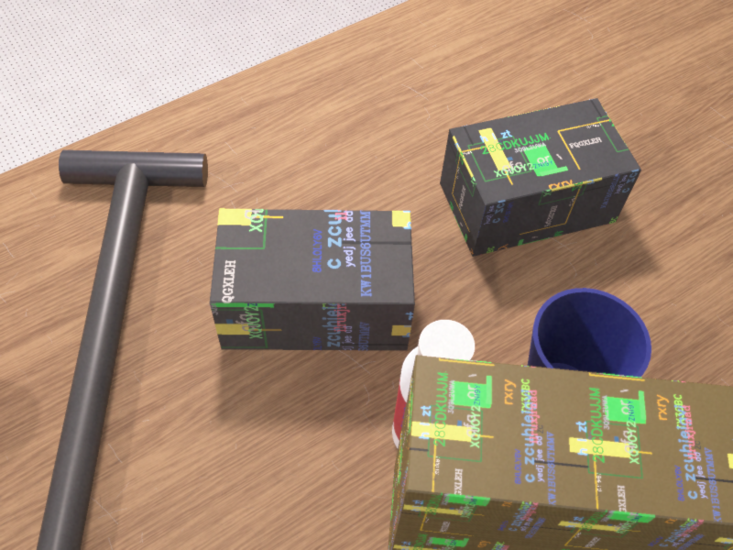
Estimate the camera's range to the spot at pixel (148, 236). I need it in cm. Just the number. 62.5
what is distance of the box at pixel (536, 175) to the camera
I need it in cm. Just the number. 58.4
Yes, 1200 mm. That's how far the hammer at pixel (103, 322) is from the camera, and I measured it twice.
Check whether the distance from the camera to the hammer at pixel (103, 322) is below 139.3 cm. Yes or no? yes
